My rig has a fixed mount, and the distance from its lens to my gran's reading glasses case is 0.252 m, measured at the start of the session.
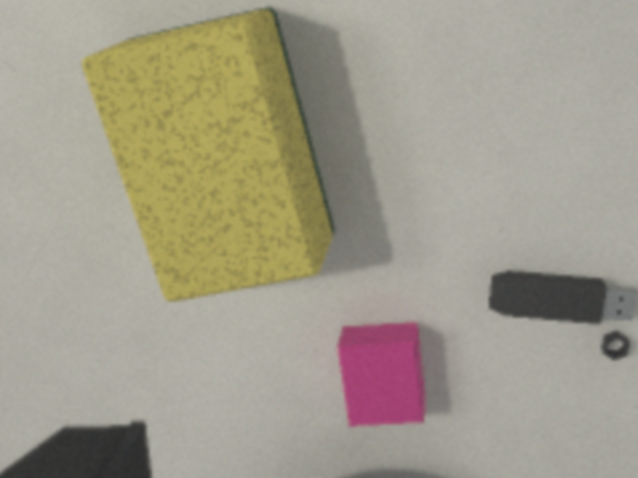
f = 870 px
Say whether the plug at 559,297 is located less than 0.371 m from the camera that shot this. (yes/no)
yes
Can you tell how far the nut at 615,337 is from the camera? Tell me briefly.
I'd say 0.317 m.
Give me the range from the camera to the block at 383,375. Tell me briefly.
0.324 m.
